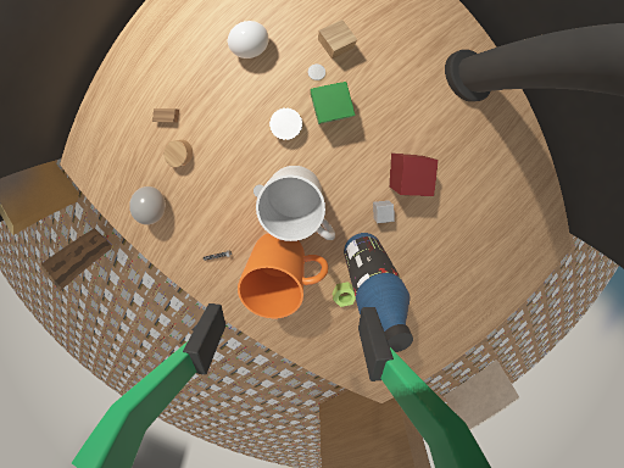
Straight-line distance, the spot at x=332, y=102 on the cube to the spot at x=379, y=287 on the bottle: 22.9 cm.
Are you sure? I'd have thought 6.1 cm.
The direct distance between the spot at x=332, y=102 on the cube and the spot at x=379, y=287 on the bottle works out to 22.9 cm.
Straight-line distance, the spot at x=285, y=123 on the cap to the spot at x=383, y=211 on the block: 18.9 cm.
